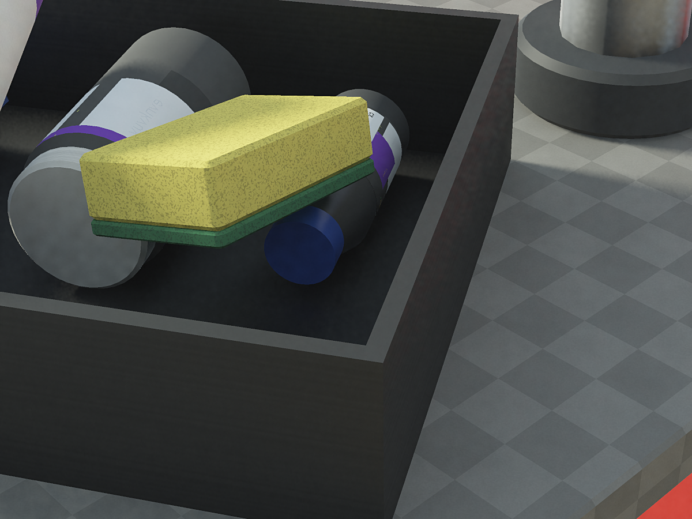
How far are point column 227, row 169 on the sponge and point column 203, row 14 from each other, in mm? 202 mm.
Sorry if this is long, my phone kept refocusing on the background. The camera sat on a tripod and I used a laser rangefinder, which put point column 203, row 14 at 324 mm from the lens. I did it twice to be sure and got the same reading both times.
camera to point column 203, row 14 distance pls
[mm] 324 mm.
